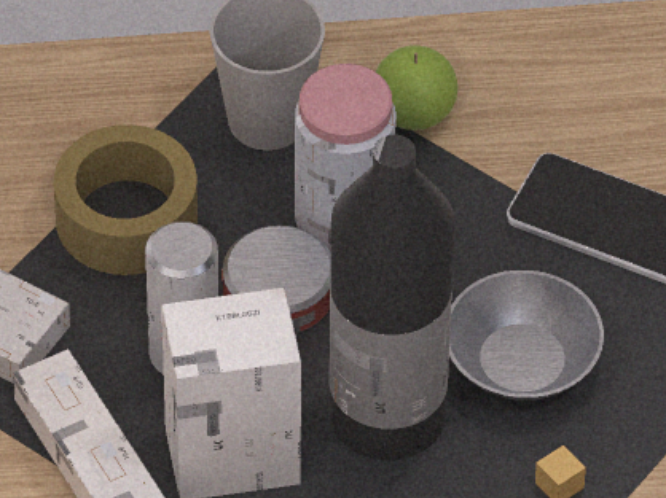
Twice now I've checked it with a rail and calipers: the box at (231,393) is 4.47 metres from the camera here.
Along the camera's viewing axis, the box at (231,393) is 4.47 metres out.
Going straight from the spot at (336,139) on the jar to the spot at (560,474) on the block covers 0.37 metres.
